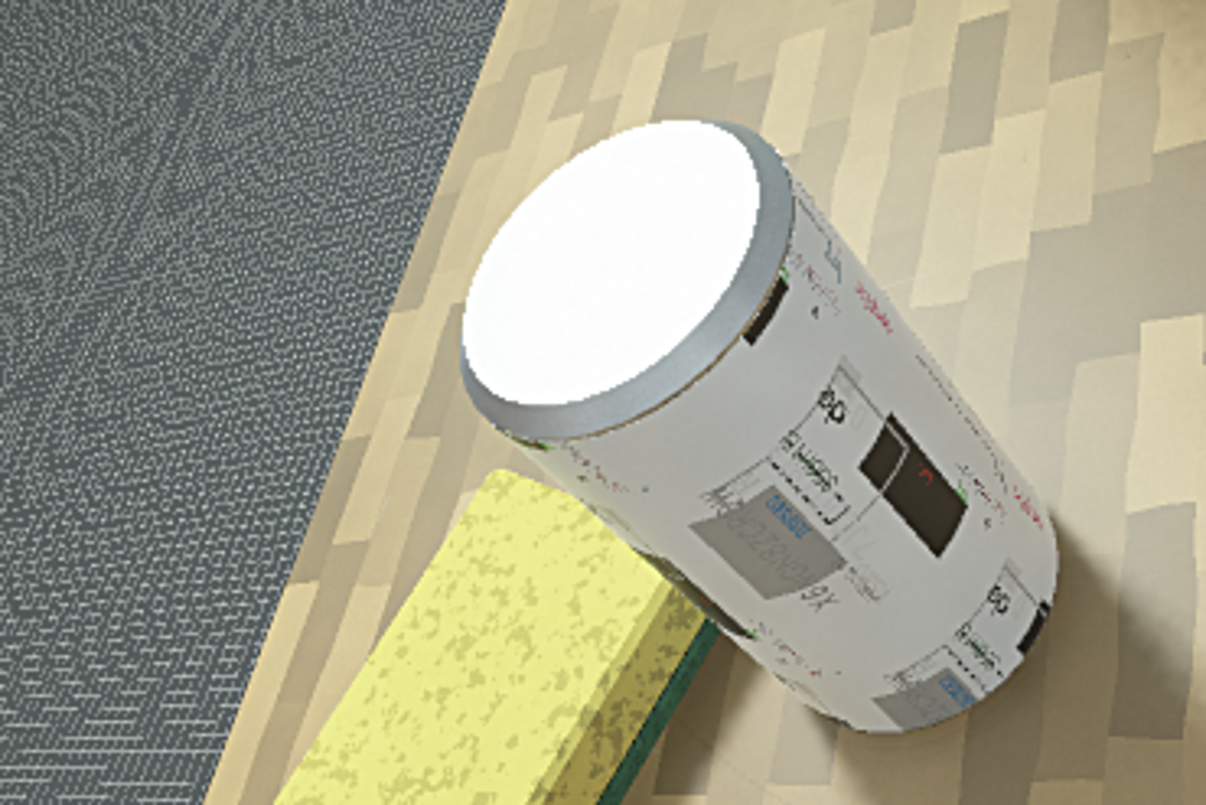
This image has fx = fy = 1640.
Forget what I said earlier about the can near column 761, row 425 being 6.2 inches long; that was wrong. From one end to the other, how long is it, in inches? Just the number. 5.2
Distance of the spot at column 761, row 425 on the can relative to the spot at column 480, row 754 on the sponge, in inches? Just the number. 5.3
